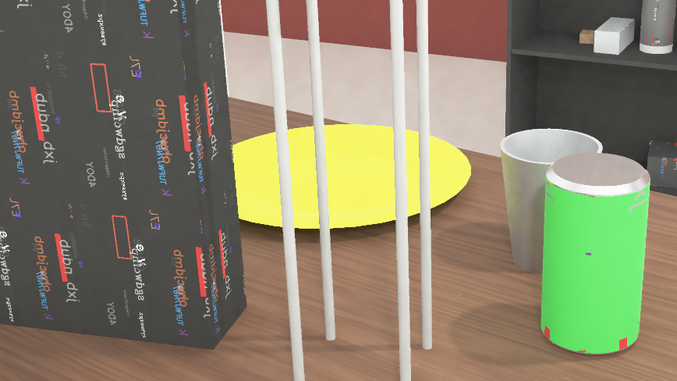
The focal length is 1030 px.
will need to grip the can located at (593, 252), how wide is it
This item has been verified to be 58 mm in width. The width of the can located at (593, 252) is 58 mm.
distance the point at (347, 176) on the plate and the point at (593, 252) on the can As the crow flies, the point at (347, 176) on the plate to the point at (593, 252) on the can is 339 mm.
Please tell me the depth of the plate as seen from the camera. The camera is separated from the plate by 888 mm.
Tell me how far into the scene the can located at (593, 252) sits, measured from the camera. The camera sees the can located at (593, 252) at a depth of 590 mm.
